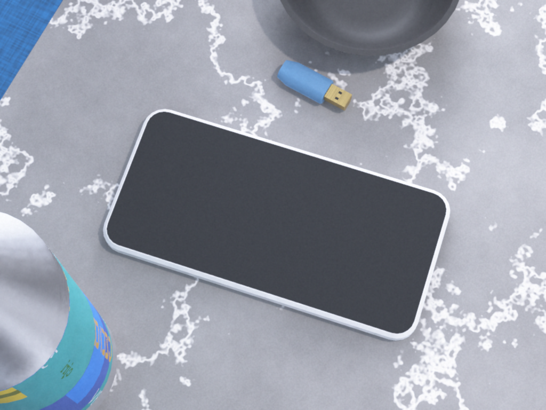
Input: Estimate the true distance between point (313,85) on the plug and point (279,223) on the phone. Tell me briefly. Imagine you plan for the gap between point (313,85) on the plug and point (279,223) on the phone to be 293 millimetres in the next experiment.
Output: Roughly 75 millimetres in a straight line.
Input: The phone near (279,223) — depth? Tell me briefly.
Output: Maybe 532 millimetres.
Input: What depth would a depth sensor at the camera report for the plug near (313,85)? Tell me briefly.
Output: About 552 millimetres from the camera.
